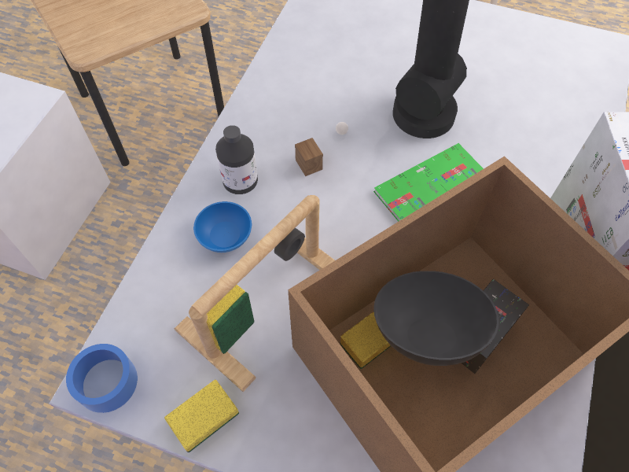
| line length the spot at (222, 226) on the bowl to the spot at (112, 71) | 1453mm |
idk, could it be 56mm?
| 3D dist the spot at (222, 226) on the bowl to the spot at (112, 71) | 1453mm |
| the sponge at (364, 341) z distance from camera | 937mm |
